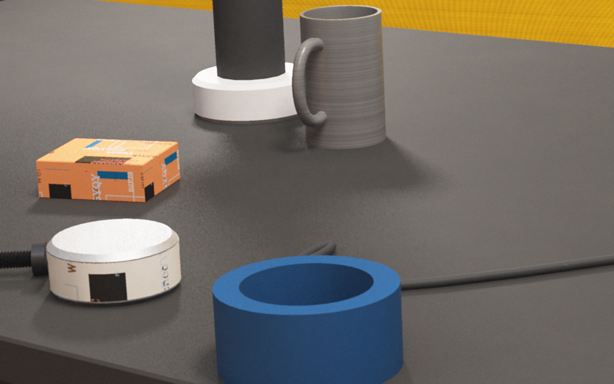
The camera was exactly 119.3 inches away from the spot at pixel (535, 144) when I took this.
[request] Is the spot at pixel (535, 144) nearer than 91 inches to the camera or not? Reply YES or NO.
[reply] NO.
